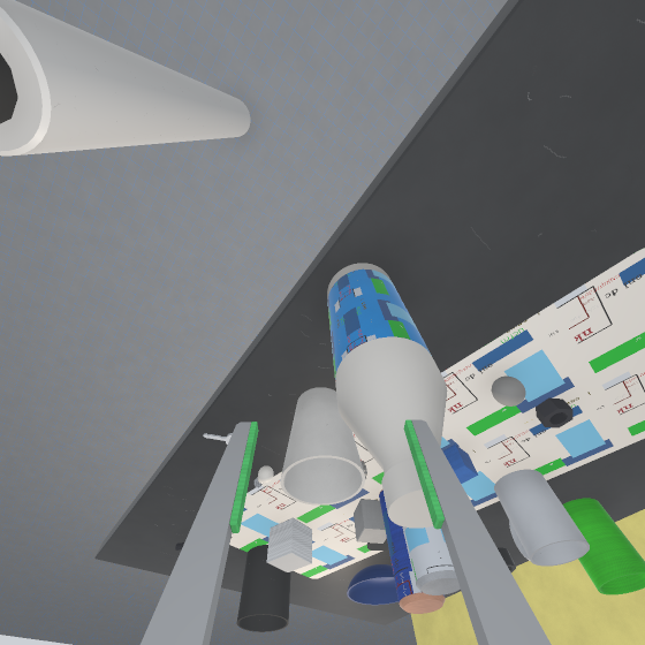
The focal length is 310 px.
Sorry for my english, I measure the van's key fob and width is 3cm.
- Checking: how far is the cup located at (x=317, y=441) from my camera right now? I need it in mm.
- 282 mm.
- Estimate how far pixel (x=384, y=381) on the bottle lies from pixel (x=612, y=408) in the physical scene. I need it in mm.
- 412 mm.
